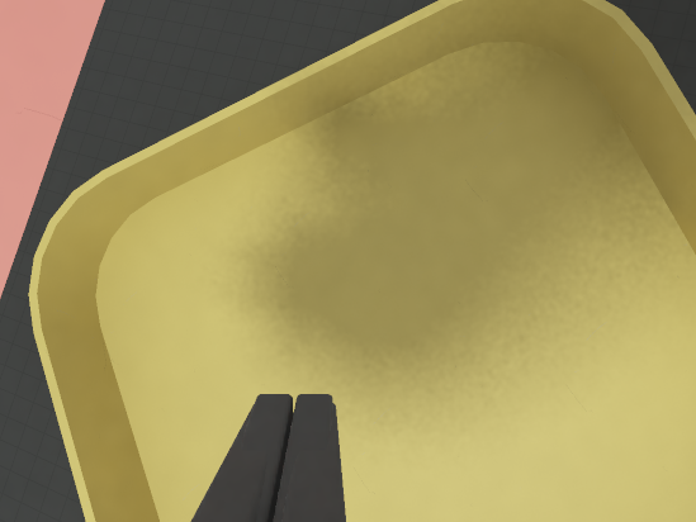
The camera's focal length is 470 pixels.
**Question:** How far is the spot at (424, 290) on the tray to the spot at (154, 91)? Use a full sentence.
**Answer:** The Euclidean distance from the spot at (424, 290) on the tray to the spot at (154, 91) measures 16.9 cm.

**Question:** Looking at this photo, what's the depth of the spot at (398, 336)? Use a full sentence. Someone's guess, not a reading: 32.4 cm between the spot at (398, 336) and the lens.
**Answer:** The camera sees the spot at (398, 336) at a depth of 19.8 cm.

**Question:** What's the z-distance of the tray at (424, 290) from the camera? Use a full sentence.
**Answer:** The distance between the lens and the tray at (424, 290) is 19.9 cm.

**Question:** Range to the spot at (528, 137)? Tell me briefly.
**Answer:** The spot at (528, 137) sits 19.8 cm from the camera.

